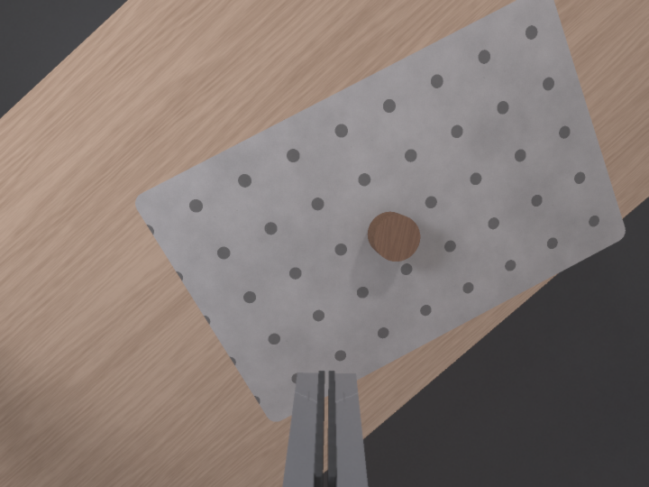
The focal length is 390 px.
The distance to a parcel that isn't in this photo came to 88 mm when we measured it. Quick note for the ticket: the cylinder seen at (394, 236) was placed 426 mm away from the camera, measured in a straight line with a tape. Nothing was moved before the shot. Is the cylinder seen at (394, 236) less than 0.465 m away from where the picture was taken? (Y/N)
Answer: Y
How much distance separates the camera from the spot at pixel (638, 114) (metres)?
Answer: 0.468 m
